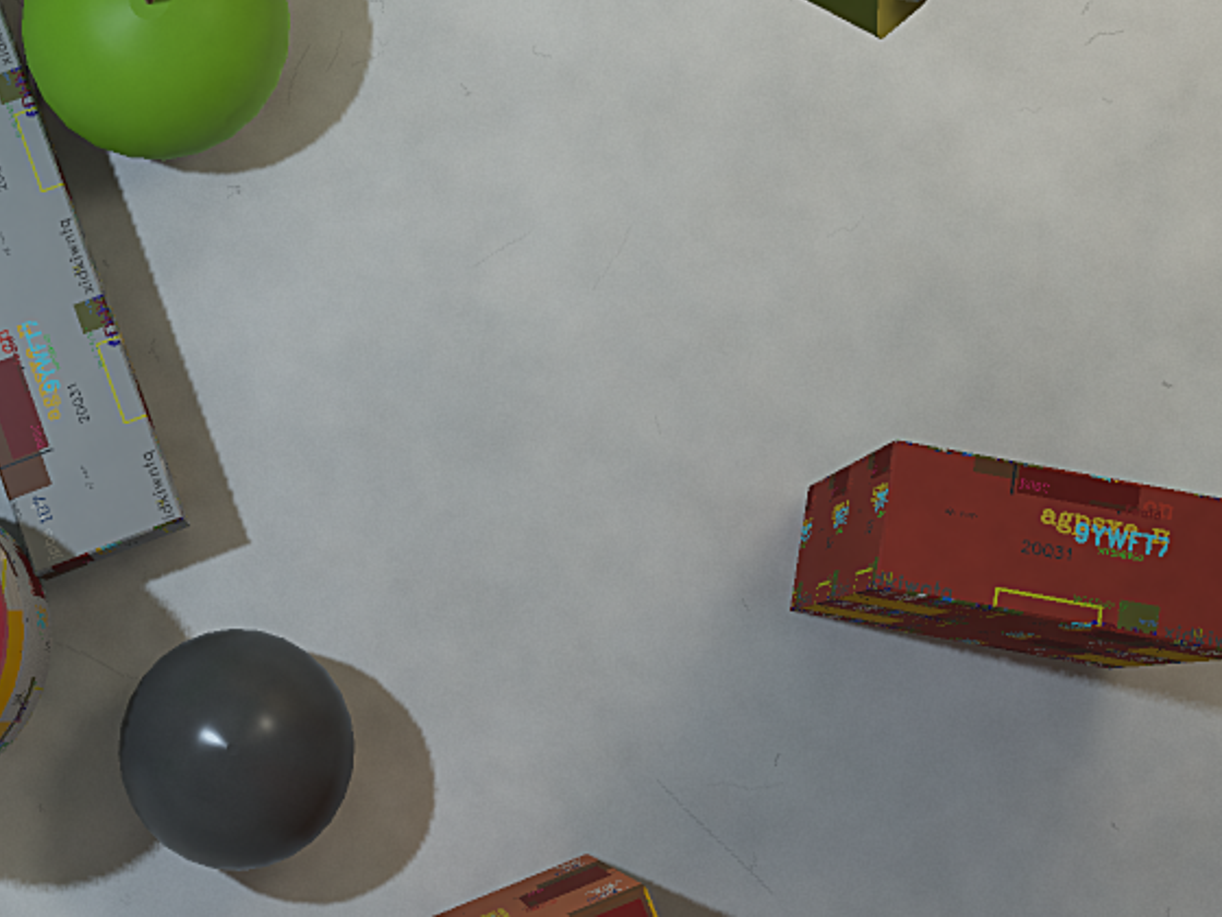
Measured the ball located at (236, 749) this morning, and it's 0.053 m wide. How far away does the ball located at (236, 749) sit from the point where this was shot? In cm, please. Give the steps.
Physical size: about 5.3 cm (given)
Edges: (152, 833), (320, 665)
Size in pixels = sqrt((320 - 152)^2 + (833 - 665)^2) = 238 px
Focal length: about 3450 px
Distance from the camera = focal length * physical size / size in pixels = 3450 * 5.3 / 238 = 76.8 cm
